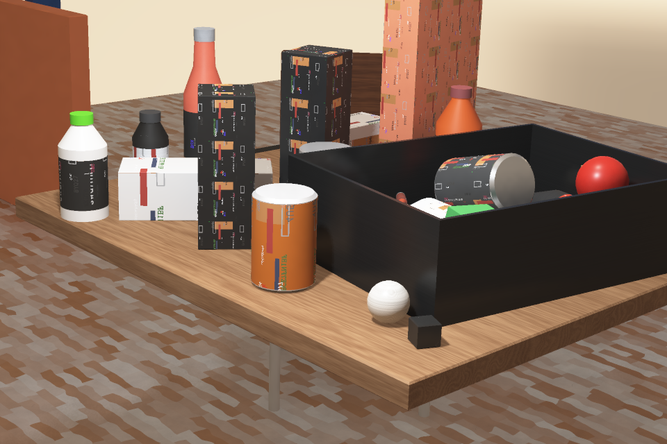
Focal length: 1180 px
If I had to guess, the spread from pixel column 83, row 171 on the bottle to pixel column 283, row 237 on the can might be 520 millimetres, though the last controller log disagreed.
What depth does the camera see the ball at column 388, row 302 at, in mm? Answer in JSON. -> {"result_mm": 1226}
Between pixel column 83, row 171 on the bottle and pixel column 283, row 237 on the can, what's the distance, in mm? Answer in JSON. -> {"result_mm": 363}
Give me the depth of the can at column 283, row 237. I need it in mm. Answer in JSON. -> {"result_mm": 1302}
